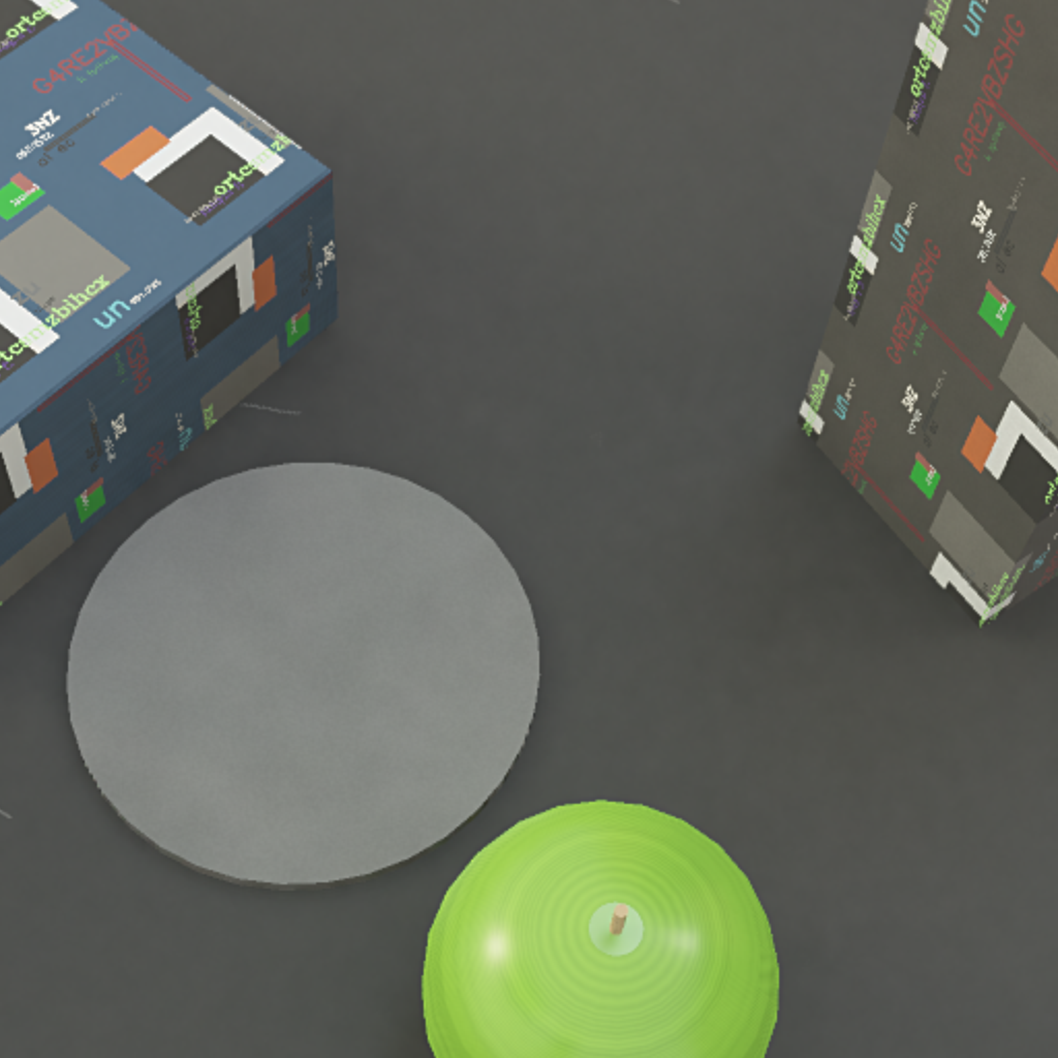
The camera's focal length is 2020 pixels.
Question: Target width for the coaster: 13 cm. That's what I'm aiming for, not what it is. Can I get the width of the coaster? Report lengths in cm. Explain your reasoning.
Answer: Distance ≈ 45.4 cm
Edges: (69, 676), (538, 676)
Size in the image = 538 - 69 = 469 px
Physical size = distance * size in the image / focal length = 45.4 * 469 / 2020 = 10.5 cm
